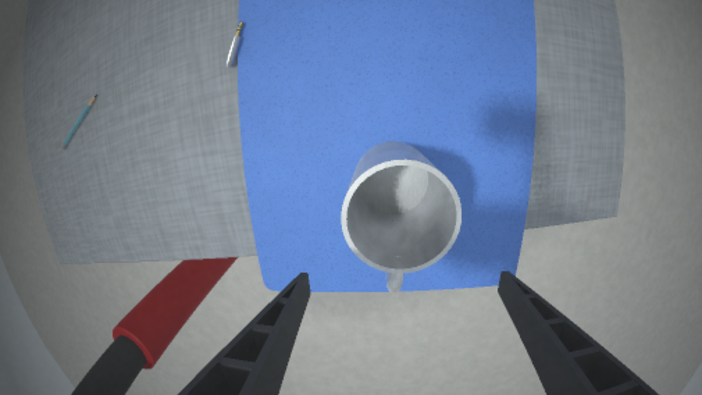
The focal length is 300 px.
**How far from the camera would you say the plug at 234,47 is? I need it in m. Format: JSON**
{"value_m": 0.226}

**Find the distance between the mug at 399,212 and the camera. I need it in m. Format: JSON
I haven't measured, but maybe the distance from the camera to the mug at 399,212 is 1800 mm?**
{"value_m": 0.26}

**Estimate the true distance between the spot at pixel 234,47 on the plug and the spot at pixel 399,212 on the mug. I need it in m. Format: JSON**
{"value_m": 0.209}

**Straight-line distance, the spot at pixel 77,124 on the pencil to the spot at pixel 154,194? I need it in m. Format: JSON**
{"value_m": 0.165}

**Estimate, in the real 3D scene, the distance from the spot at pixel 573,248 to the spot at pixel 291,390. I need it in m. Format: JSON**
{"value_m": 1.868}

